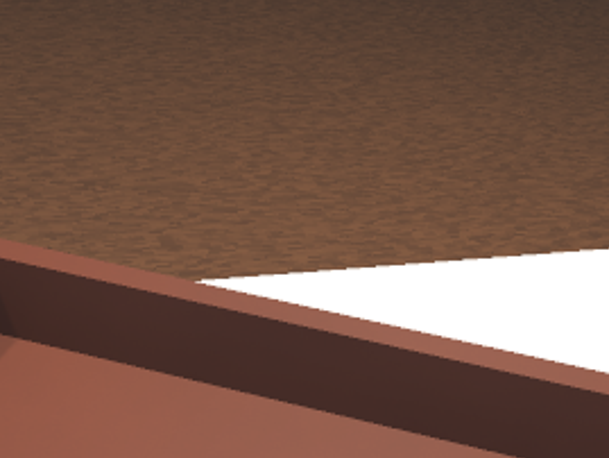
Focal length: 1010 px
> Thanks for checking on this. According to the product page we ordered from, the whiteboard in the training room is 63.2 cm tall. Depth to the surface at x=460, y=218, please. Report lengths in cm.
228
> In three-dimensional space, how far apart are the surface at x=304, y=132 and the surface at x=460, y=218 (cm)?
54.3
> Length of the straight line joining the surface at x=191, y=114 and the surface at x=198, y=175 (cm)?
37.2
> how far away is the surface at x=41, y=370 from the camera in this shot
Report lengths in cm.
21.4
